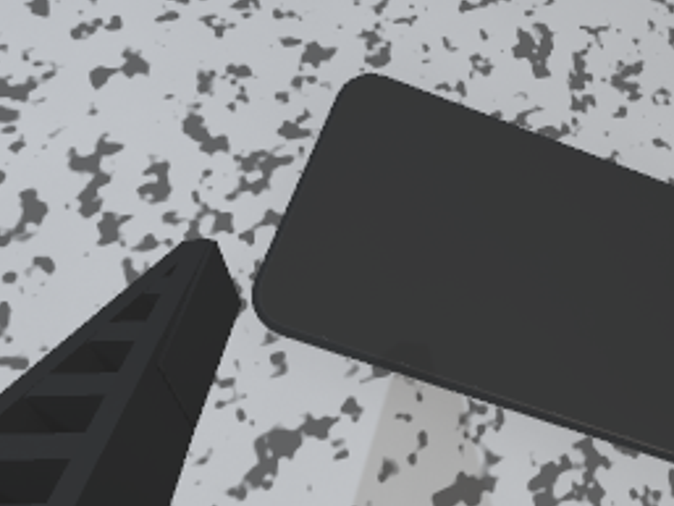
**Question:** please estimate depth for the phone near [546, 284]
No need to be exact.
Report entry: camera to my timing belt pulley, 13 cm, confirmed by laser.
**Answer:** Around 17 cm.

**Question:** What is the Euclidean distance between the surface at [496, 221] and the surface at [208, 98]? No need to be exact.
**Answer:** Around 8 cm.

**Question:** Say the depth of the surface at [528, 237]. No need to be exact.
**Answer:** Around 17 cm.

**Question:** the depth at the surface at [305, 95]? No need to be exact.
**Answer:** Around 19 cm.

